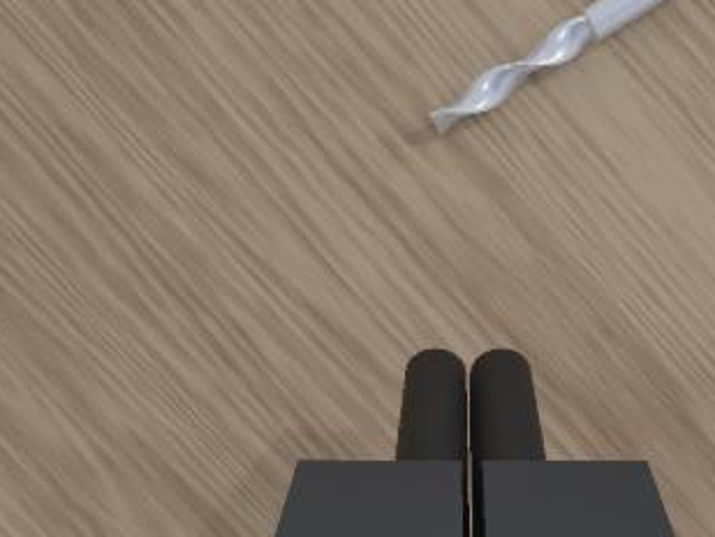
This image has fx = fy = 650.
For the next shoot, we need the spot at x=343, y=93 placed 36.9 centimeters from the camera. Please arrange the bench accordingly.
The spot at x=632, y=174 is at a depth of 13.9 centimeters.
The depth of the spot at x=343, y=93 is 15.1 centimeters.
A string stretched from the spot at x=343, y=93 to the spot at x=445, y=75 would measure 2.3 centimeters.
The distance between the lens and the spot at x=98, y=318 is 16.4 centimeters.
